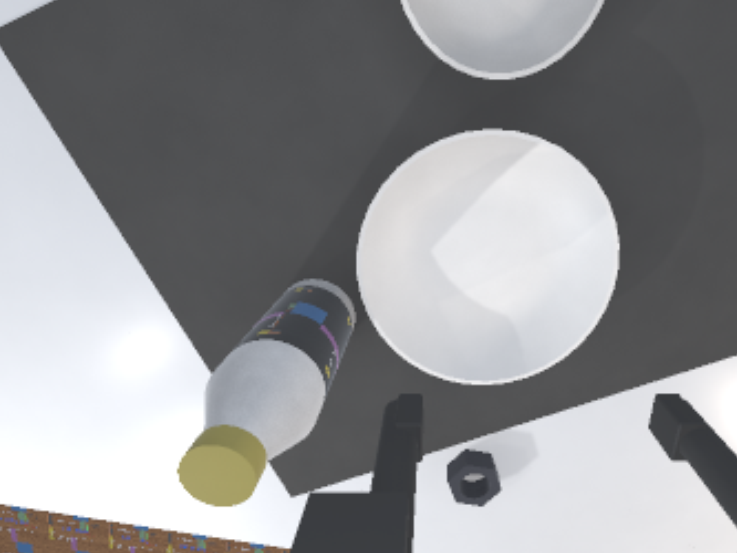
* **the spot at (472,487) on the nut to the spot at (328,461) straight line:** 12.1 cm
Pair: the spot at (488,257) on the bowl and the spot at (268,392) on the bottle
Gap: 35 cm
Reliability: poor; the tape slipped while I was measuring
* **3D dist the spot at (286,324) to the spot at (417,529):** 25.5 cm
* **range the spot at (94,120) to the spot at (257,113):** 10 cm
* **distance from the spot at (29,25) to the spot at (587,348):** 40.1 cm
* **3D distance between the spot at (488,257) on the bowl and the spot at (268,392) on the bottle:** 17.4 cm
